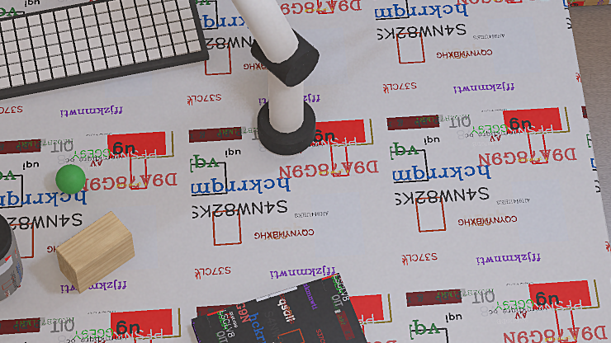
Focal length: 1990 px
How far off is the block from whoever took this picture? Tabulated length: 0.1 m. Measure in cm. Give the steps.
True size: about 10.0 cm (given)
Opposite edges: (63, 273), (127, 229)
Size in the image = sqrt((127 - 63)^2 + (273 - 229)^2) = 78 px
Distance = focal length * true size / size in the image = 1990 * 10.0 / 78 = 255.1 cm
